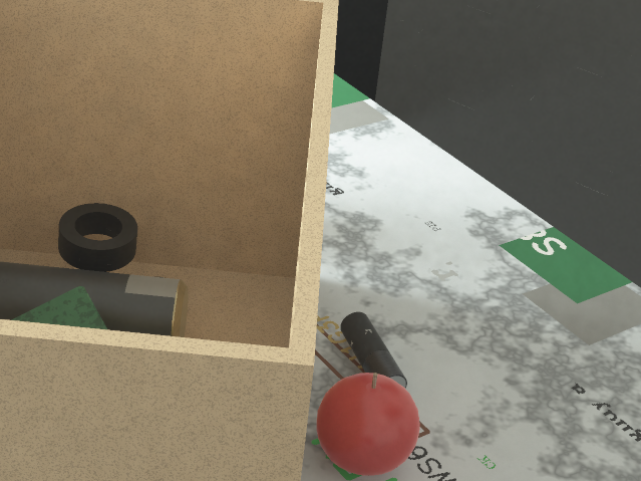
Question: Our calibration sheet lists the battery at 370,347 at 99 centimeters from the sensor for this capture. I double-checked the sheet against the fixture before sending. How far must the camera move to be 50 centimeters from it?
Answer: 49 centimeters

